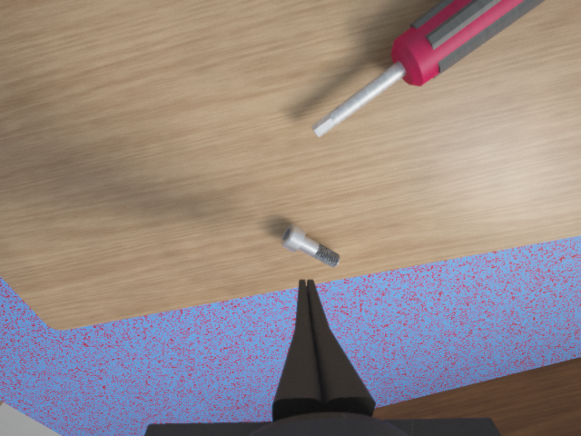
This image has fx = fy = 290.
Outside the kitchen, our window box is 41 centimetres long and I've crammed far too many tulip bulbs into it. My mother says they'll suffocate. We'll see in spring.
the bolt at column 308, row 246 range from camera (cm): 17.7
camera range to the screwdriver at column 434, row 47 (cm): 11.6
